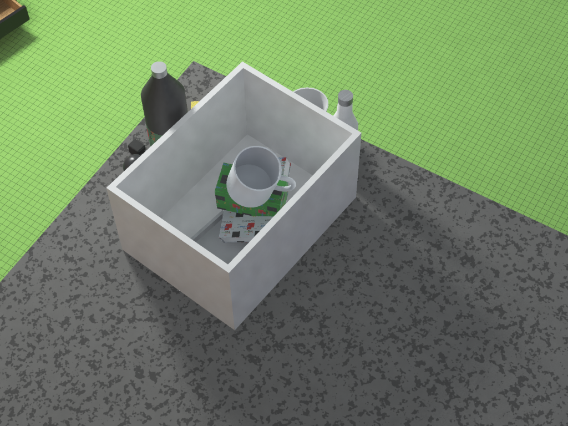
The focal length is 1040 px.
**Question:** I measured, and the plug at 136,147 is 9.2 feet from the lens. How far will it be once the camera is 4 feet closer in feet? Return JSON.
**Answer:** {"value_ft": 5.2}

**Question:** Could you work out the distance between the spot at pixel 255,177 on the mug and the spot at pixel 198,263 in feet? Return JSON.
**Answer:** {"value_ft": 1}

